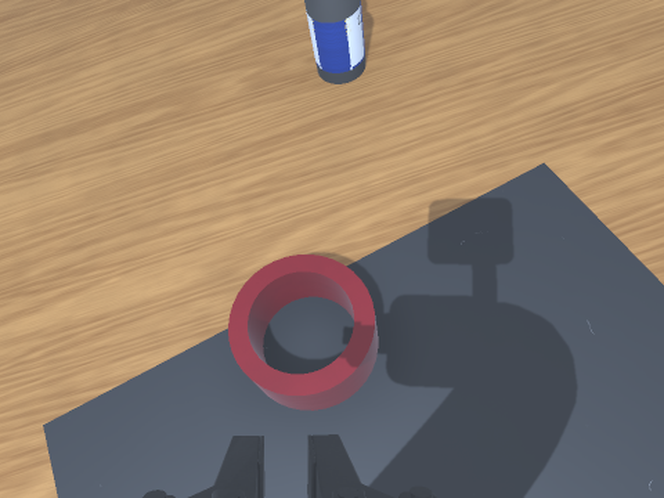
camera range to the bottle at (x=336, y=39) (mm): 487
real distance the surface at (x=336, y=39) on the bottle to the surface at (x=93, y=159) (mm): 274
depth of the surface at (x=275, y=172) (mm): 494
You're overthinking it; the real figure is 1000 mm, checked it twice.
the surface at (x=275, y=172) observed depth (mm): 1000
